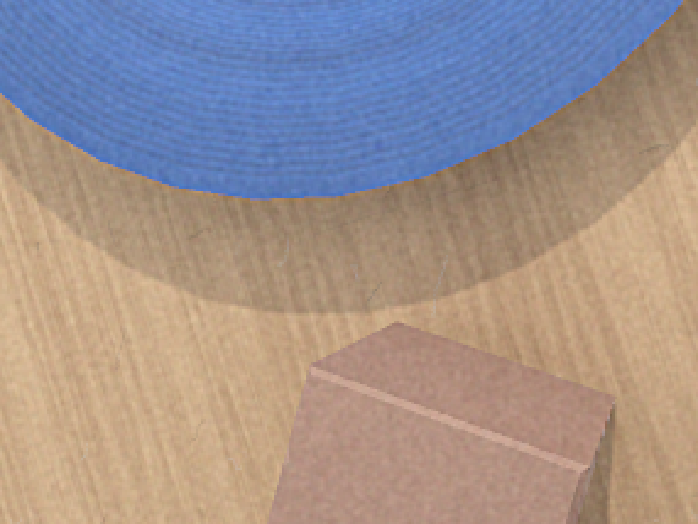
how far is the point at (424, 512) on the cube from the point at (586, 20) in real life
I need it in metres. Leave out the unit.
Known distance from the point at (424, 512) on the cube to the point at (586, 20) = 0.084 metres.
0.084

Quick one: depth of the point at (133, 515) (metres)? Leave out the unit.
0.216

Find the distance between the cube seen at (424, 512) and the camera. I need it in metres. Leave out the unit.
0.143

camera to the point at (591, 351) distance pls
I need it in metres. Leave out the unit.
0.176

